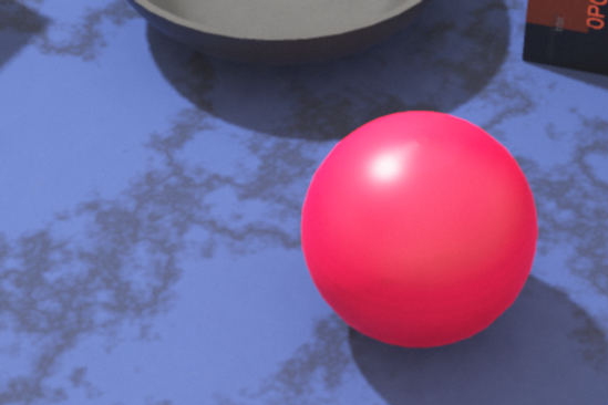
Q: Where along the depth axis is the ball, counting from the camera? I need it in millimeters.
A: 409
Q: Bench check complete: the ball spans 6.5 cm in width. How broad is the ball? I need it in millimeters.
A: 65
